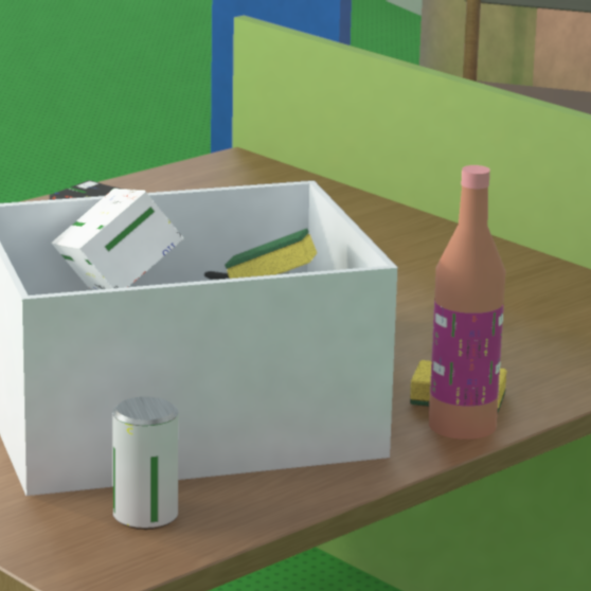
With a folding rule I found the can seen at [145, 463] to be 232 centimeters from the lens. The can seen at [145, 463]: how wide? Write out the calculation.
Distance ≈ 232.0 cm (from the question)
Endpoints: (113, 463), (177, 463)
Size in pixels = 177 - 113 = 64 px
Focal length ≈ 2310 px
Actual size = distance × size in pixels / focal length = 232.0 × 64 / 2310 = 6.4 cm
